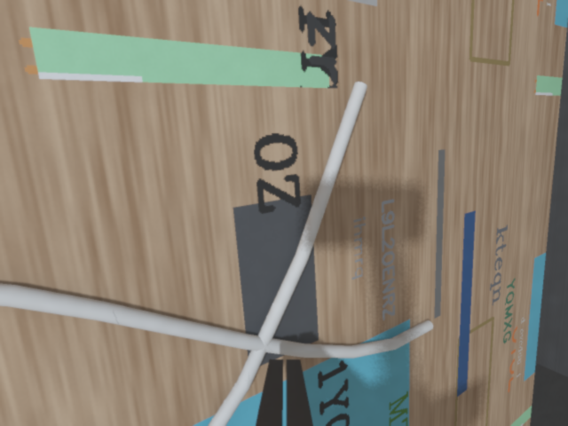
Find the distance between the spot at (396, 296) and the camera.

164 mm

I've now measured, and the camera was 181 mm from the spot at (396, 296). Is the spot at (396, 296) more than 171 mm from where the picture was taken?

Yes

